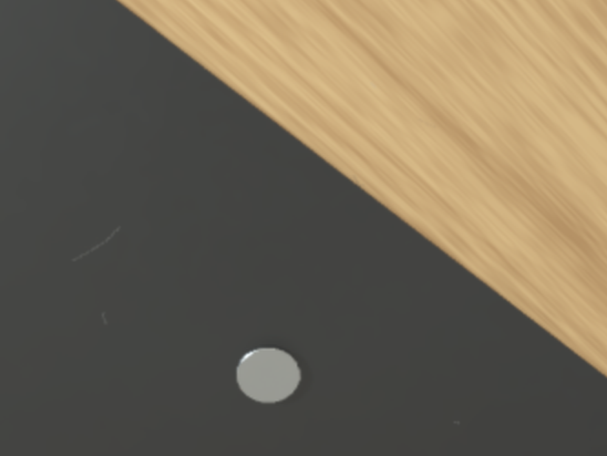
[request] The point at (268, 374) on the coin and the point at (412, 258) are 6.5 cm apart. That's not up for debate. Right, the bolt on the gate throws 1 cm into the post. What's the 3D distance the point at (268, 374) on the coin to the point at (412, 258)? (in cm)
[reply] 6.5
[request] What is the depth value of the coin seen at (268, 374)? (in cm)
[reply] 24.1
